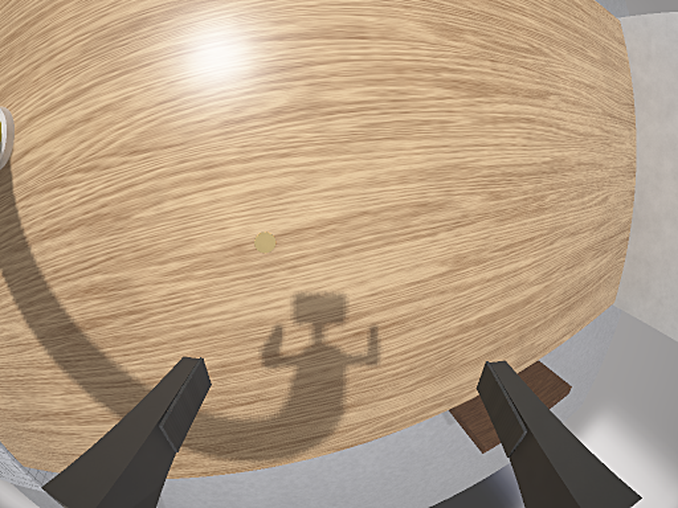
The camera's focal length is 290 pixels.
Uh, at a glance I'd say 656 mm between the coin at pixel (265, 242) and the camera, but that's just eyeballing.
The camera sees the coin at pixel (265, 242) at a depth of 329 mm.
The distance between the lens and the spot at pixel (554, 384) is 1311 mm.
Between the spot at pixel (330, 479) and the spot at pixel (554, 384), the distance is 1920 mm.
